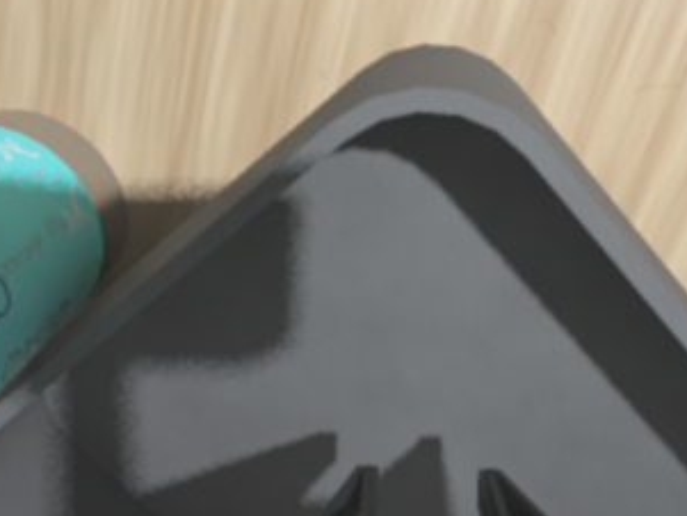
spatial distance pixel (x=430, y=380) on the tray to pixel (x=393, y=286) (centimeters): 2.9
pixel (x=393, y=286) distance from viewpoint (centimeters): 18.4
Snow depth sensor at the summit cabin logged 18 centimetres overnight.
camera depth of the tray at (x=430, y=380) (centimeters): 19.5
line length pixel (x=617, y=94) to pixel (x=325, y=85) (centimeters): 6.8
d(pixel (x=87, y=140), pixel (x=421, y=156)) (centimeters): 8.4
